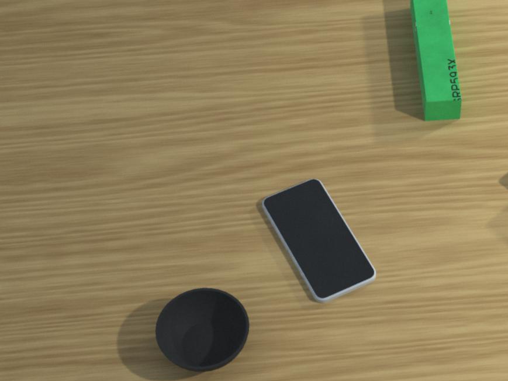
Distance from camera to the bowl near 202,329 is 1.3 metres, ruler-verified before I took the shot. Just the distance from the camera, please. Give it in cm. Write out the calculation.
Distance from the camera = 130.0 cm (your figure)
No estimate is needed, so the answer is 130.0 cm.
